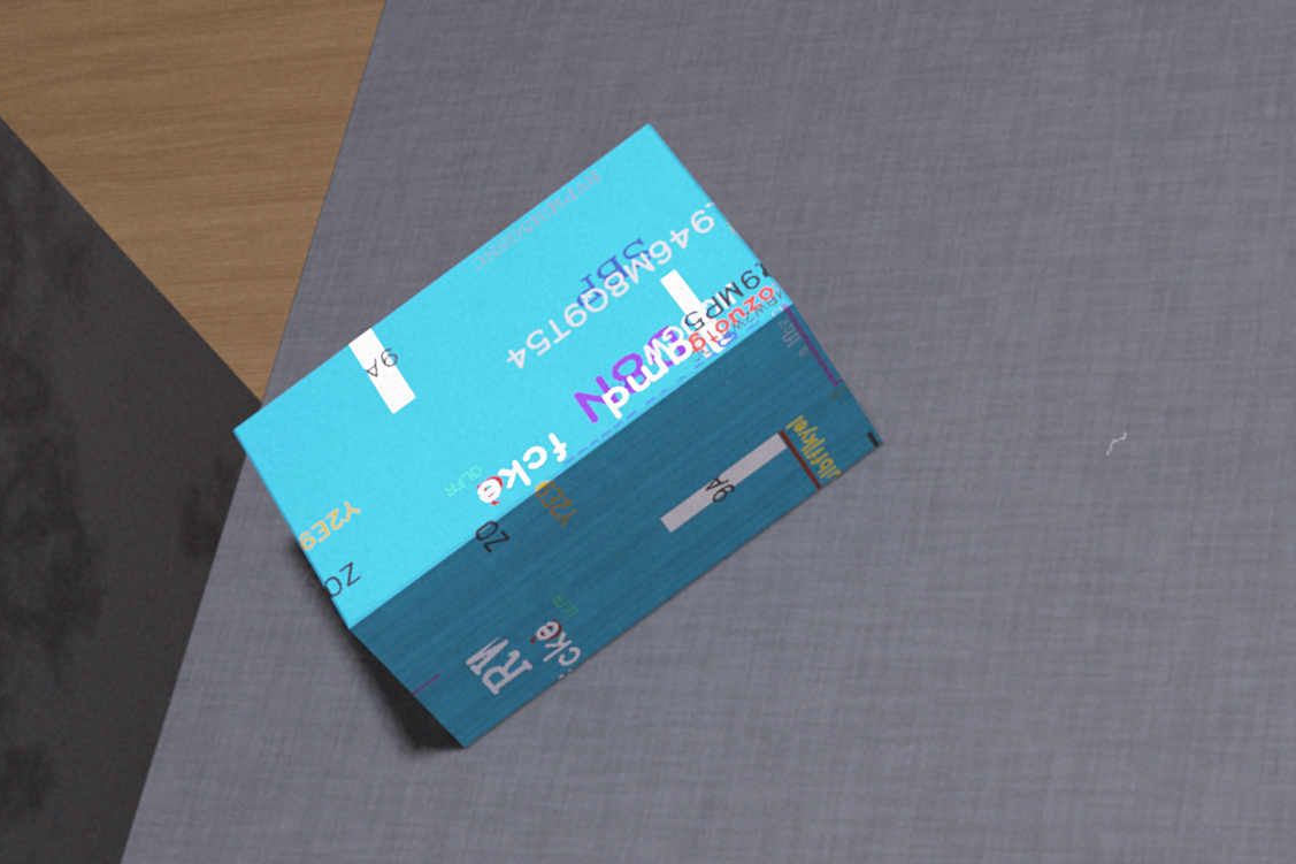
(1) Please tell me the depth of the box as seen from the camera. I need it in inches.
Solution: 31.1
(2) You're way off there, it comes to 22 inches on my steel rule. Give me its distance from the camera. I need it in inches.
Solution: 22
